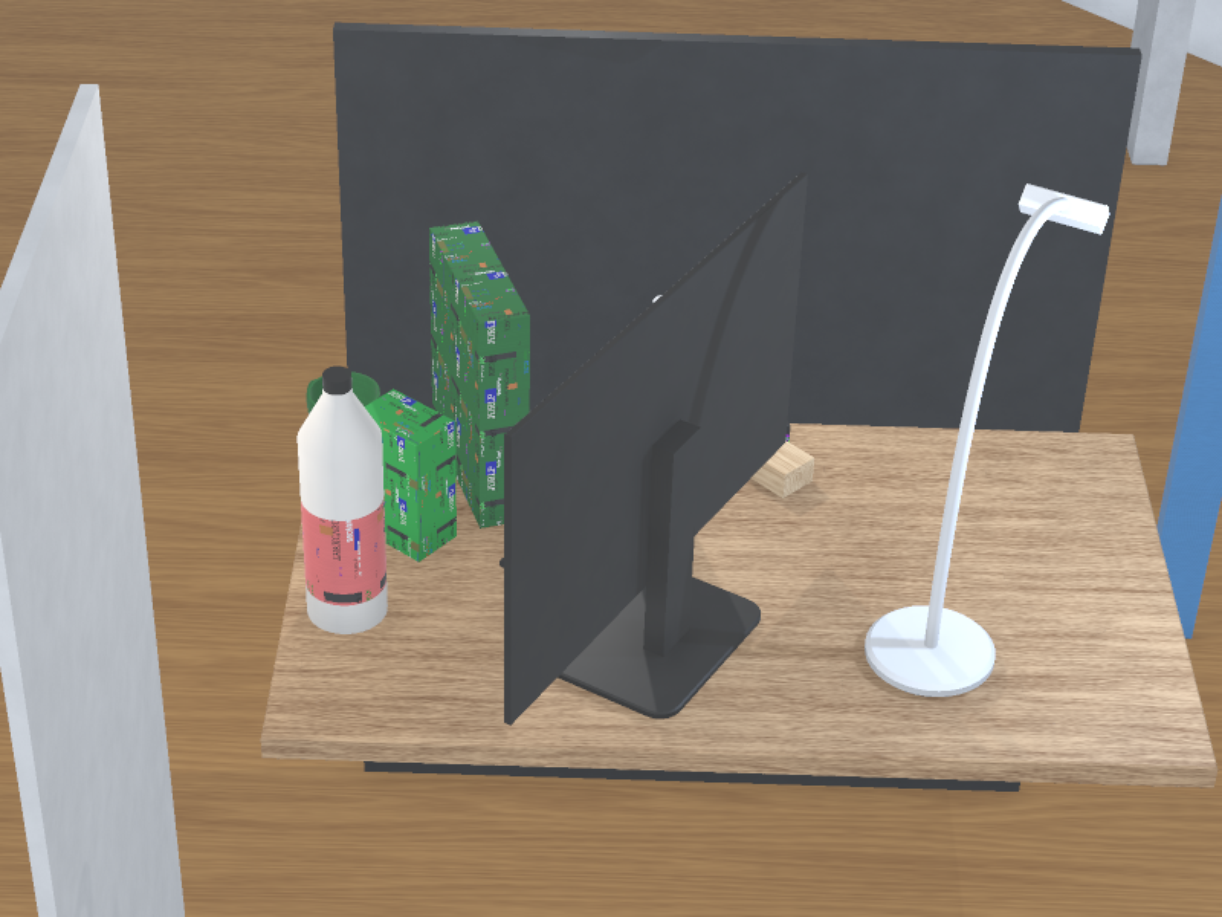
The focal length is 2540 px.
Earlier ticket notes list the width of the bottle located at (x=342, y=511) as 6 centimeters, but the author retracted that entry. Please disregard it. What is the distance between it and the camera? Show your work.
True size ~ 8.6 cm
Edge pixels: (301, 501), (384, 499)
Size in the image = sqrt((384 - 301)**2 + (501 - 499)**2) = 83 px
Distance = focal length * true size / size in the image = 2540 * 8.6 / 83 = 263.2 cm
